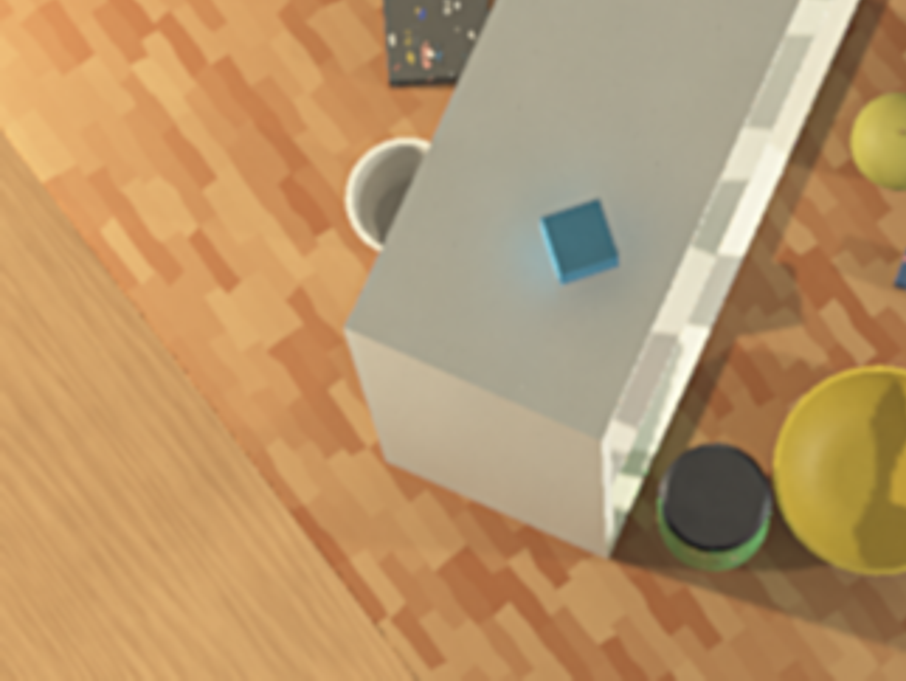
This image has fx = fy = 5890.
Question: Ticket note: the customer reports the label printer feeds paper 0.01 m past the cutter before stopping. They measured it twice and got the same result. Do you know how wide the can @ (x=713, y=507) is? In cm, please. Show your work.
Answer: Depth ≈ 389.4 cm
Edge pixels: (659, 506), (769, 506)
Size in pixels = 769 − 659 = 110 px
True size = depth × size in pixels / focal length = 389.4 × 110 / 5890 = 7.3 cm
